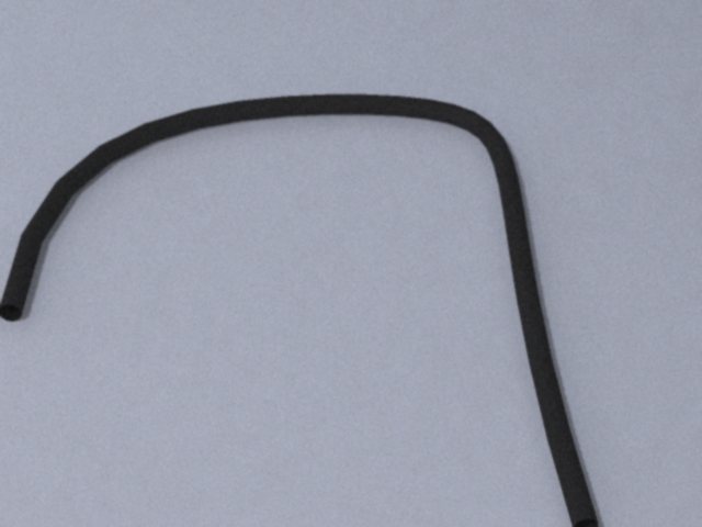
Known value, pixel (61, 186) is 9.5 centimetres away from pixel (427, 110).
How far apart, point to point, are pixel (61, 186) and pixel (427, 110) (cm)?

9.5

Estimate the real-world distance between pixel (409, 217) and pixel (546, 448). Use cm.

7.9

